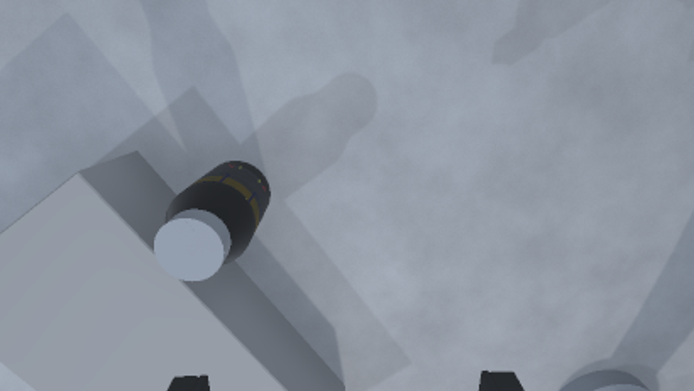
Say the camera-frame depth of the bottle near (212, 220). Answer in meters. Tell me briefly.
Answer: Its depth is about 0.18 metres.
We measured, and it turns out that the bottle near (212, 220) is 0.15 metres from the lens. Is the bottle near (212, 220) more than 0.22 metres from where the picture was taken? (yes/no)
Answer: no
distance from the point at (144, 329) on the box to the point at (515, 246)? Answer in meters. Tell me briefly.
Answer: I get 0.21 metres.
